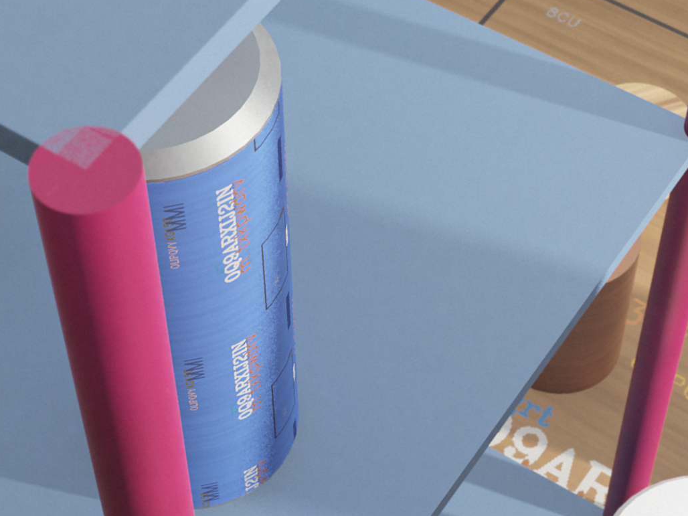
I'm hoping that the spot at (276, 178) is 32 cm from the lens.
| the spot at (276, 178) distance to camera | 38 cm |
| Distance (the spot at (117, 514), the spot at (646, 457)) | 40 cm |
